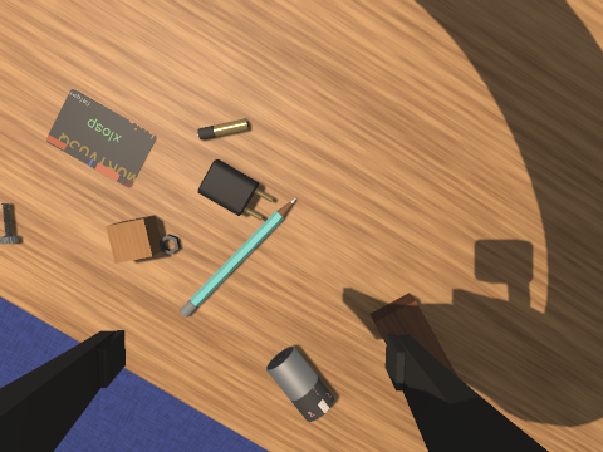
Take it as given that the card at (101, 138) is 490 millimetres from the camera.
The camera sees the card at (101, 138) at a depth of 490 millimetres.
